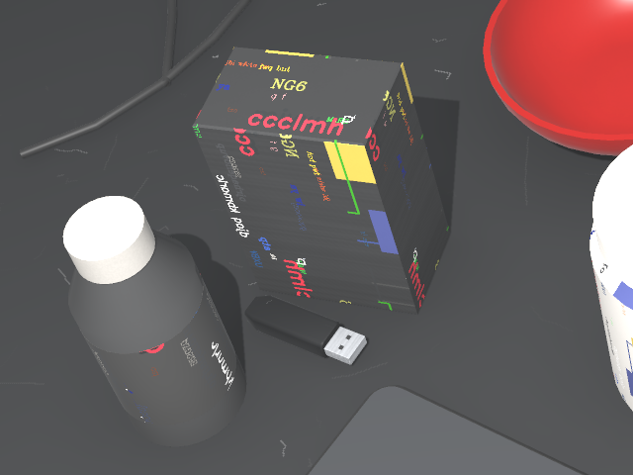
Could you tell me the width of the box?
Just about 92 mm.
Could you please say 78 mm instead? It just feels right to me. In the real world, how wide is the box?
92 mm
